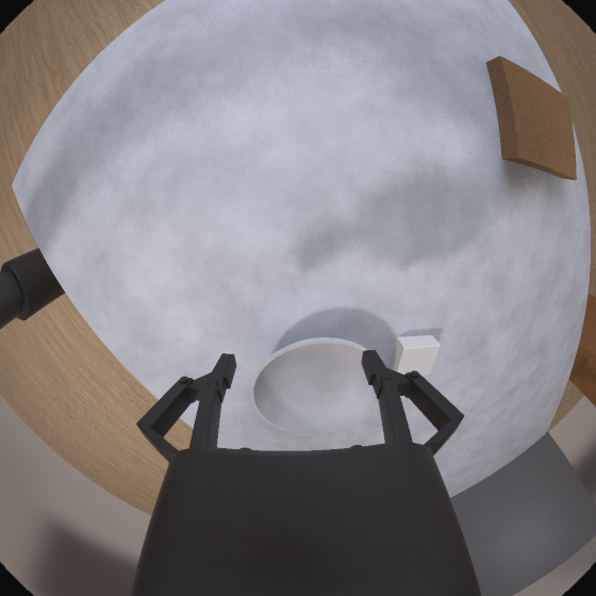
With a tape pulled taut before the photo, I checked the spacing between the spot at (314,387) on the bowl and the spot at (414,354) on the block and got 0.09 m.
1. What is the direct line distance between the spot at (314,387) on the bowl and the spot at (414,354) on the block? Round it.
Straight line: 0.09 m.
